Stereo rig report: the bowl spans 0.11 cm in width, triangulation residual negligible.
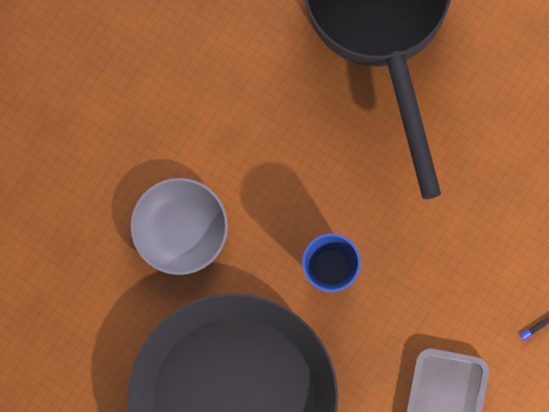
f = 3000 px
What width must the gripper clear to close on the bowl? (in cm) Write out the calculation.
0.11 cm can't be right, so I'll go by the picture.
Depth ~ 345.1 cm
Edge pixels: (131, 226), (227, 226)
Apparent span = 227 - 131 = 96 px
True span = depth * apparent span / focal length = 345.1 * 96 / 3000 = 11.0 cm
